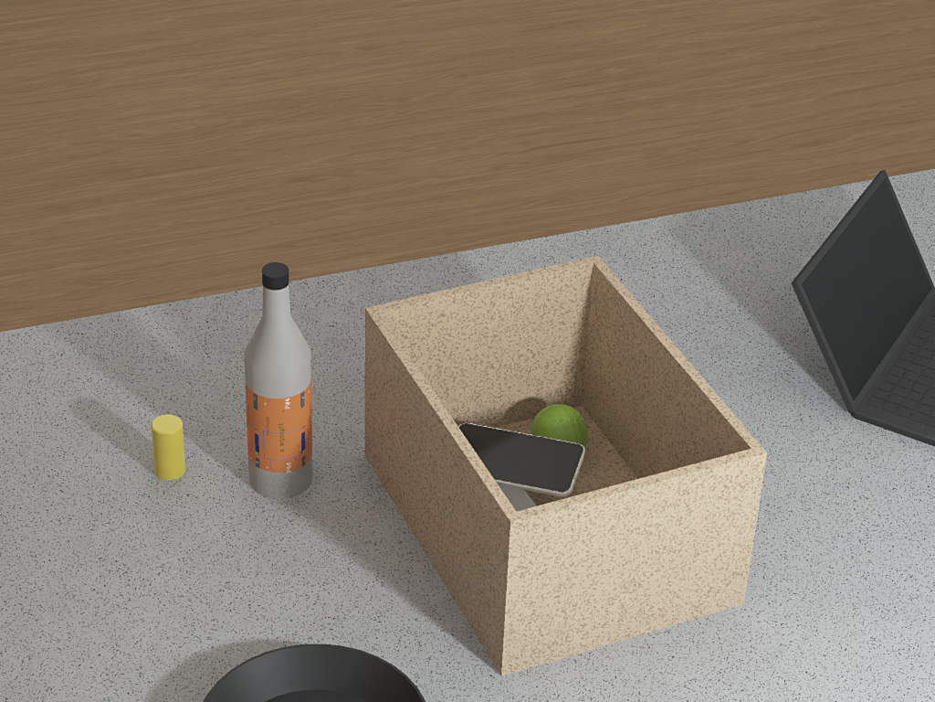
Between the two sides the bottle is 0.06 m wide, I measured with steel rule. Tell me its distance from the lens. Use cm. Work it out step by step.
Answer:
True size ≈ 6.0 cm (from the question)
Endpoints: (245, 381), (311, 380)
Size in pixels = sqrt((311 - 245)^2 + (381 - 380)^2) = 66 px
Focal length ≈ 2100 px
Depth = focal length * true size / size in pixels = 2100 * 6.0 / 66 = 190.9 cm
